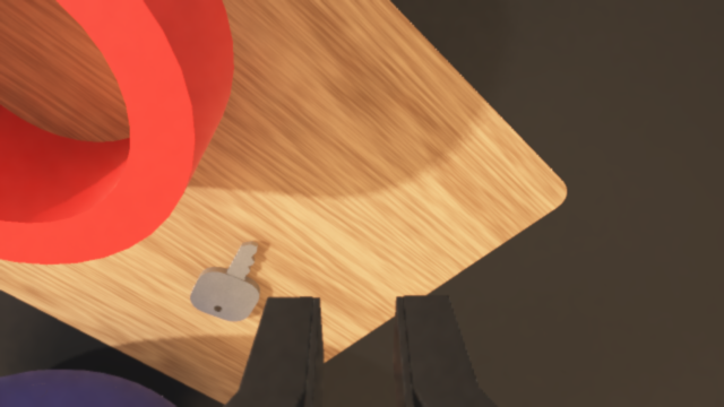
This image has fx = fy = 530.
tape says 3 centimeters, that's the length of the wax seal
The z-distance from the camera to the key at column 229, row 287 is 23 centimeters.
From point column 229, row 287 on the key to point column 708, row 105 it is 19.6 centimeters.
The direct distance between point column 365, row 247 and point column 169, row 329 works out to 10.7 centimeters.
